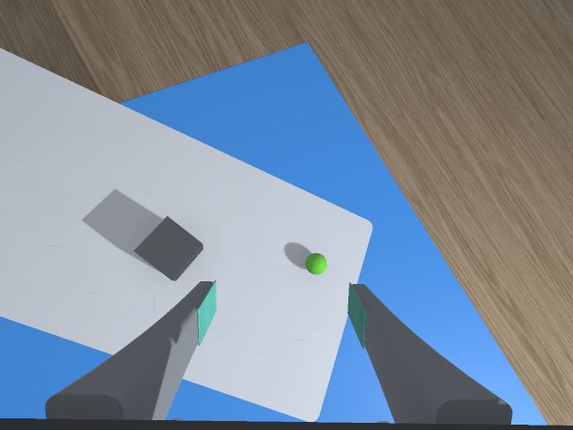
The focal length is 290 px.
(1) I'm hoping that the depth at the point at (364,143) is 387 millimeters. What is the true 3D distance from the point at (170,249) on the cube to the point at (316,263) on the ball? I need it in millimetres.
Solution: 173 millimeters
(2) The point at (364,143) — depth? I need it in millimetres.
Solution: 468 millimeters
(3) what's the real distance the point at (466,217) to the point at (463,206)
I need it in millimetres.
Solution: 54 millimeters
